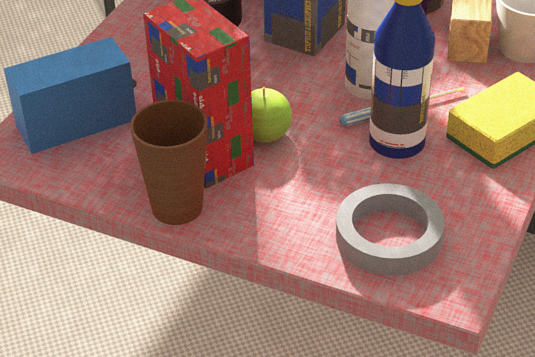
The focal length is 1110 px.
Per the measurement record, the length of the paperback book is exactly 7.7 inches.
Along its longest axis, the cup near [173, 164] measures 5 inches.
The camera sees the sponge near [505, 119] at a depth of 47 inches.
